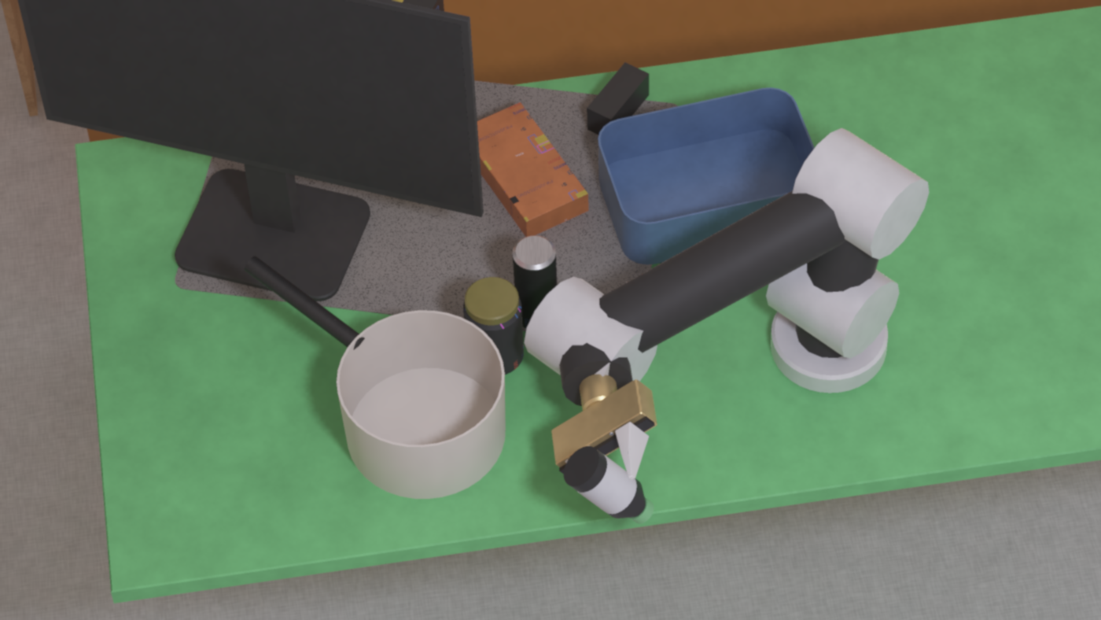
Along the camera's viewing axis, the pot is 12.4 feet out.
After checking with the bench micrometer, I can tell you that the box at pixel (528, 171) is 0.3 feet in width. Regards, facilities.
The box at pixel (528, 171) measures 0.3 feet across.
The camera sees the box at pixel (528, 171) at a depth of 12 feet.
